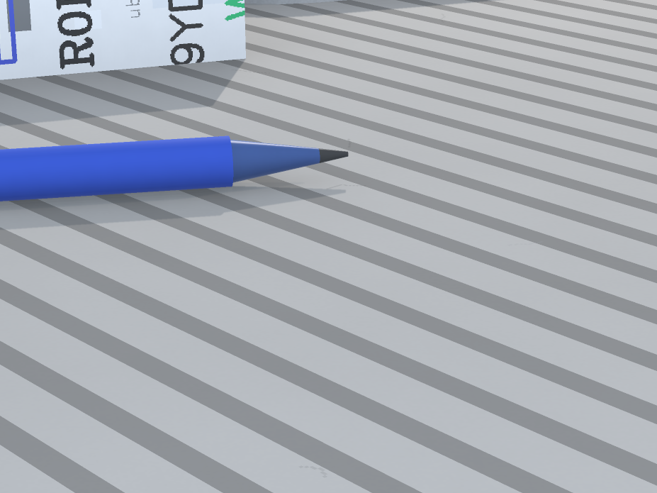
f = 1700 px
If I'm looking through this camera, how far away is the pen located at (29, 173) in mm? 326 mm
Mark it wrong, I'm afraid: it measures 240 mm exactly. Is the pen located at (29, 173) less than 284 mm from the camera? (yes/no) yes
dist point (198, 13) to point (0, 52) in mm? 38 mm
